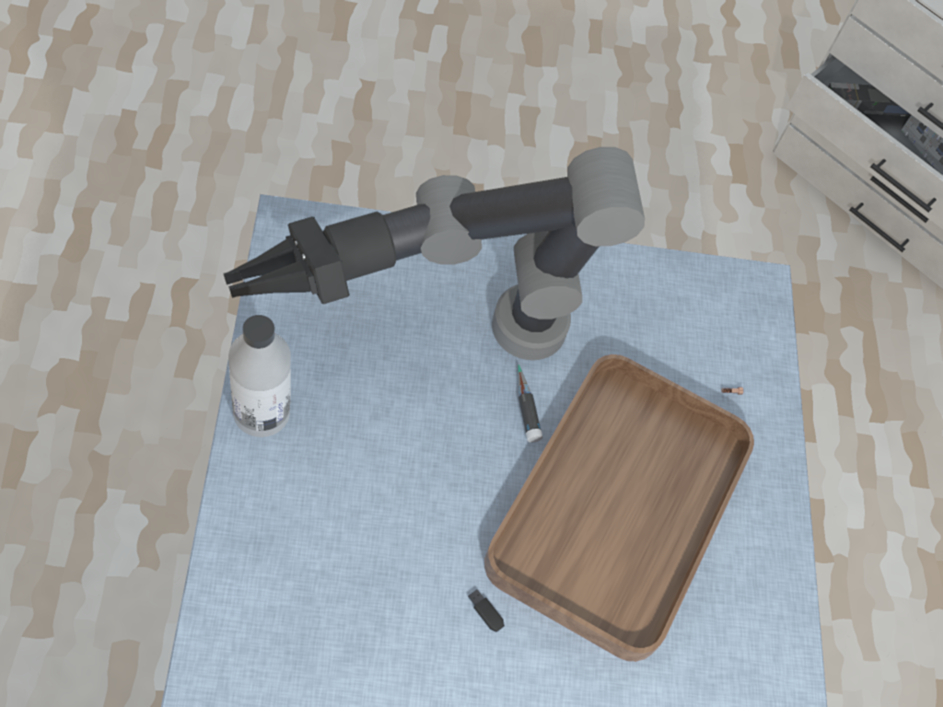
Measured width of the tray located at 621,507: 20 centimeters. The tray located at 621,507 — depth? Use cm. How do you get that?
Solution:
Real size = 20.0 cm (given)
Edges: (539, 458), (705, 552)
Size in the image = √((705 − 539)² + (552 − 458)²) = 191 px
Focal length ≈ 1190 px
Distance from the camera = focal length × real size / size in the image = 1190 × 20.0 / 191 = 124.6 cm
